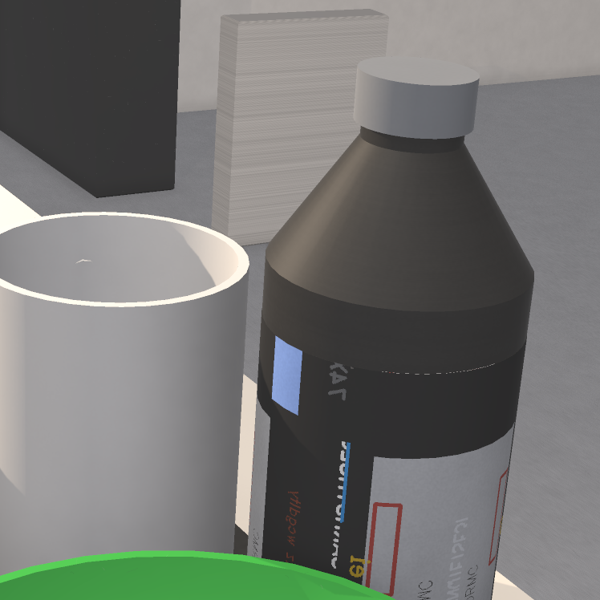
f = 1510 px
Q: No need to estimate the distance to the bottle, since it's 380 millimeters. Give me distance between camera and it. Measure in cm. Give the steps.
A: Depth ~ 38.0 cm (your figure)
No estimate is needed, so the answer is 38.0 cm.
